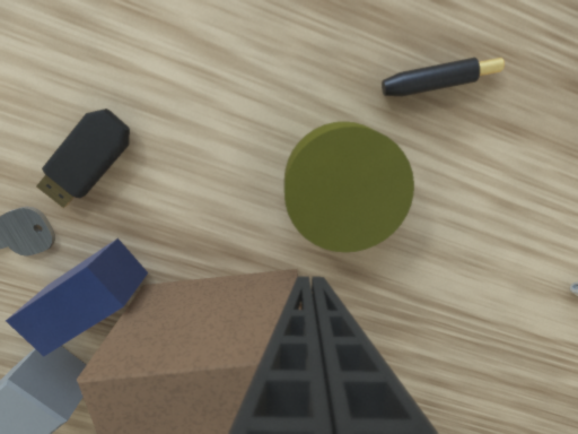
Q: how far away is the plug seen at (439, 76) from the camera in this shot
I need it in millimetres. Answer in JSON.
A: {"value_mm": 145}
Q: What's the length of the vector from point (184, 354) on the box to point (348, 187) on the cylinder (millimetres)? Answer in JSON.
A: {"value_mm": 86}
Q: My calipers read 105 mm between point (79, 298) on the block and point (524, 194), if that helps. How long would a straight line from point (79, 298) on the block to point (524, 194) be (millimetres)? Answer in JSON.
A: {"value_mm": 105}
